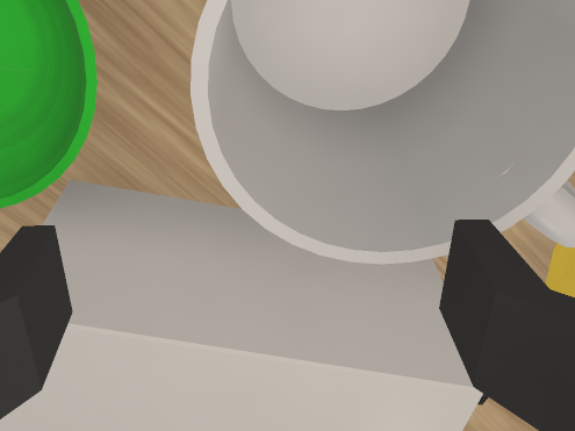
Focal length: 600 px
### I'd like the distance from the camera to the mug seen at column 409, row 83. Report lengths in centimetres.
Roughly 18.2 cm.

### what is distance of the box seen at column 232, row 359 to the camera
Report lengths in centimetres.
It's about 15 cm away.

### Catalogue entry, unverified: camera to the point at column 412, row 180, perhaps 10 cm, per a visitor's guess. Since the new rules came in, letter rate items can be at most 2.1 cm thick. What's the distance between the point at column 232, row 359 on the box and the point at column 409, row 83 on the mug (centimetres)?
About 9.6 cm, straight-line.

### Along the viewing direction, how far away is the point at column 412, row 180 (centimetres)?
Maybe 14.3 cm.

